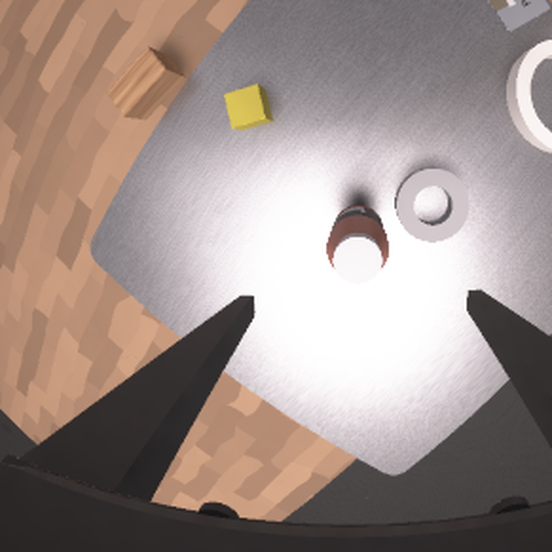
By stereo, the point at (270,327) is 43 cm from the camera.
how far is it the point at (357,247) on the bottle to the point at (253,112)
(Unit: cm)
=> 16.2
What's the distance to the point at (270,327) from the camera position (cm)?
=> 43
